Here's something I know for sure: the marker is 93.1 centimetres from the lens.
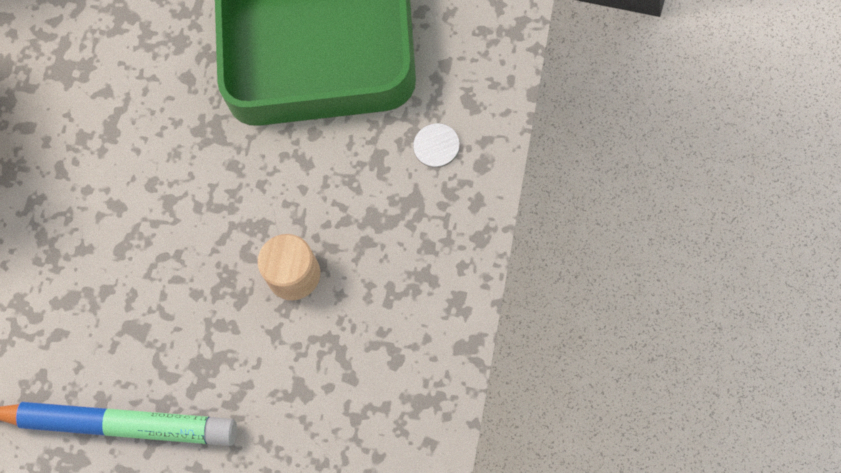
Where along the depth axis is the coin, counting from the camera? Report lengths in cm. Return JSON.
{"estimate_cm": 97.3}
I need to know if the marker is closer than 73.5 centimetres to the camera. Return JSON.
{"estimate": false}
